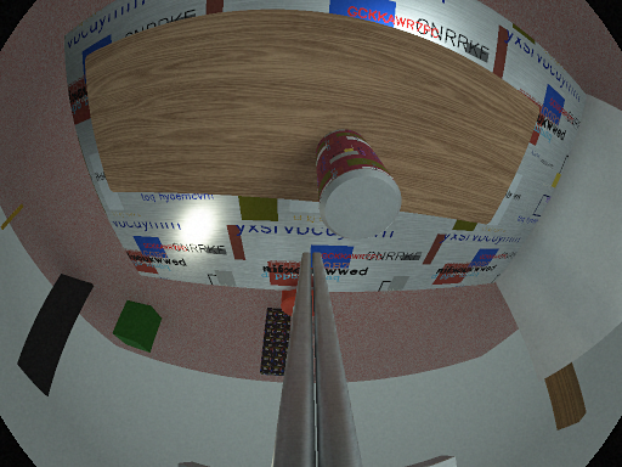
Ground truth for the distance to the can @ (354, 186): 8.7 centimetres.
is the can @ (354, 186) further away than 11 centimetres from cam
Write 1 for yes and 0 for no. 0
